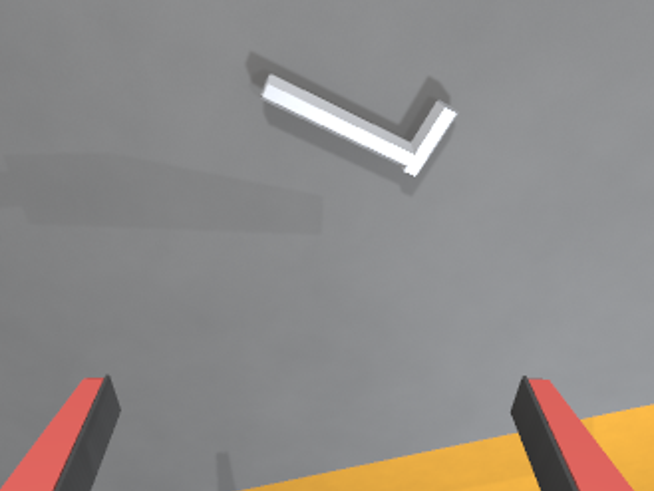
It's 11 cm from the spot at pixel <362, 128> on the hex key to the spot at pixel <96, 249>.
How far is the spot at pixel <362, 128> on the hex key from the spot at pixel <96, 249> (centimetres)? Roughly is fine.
11 cm, going by the figure you gave.

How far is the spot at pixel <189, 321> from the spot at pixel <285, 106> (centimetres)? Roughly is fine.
10 cm

